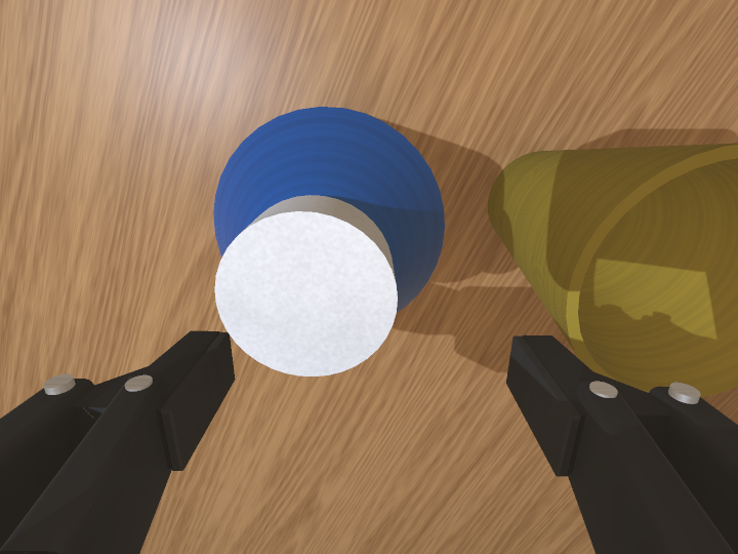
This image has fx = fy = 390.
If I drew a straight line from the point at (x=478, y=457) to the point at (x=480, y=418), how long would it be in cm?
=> 3.3 cm
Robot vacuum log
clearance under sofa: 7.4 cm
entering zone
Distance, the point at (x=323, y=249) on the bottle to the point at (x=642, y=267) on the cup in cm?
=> 14.4 cm
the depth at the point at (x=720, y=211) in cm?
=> 12.2 cm
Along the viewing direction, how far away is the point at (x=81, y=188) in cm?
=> 19.4 cm
